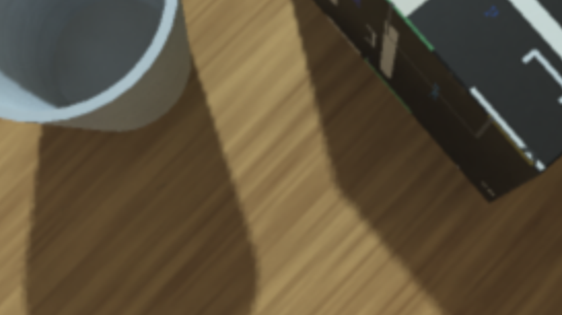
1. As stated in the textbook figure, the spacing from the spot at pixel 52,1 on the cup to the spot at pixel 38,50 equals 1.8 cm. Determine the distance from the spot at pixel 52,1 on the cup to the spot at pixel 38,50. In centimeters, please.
1.8 cm
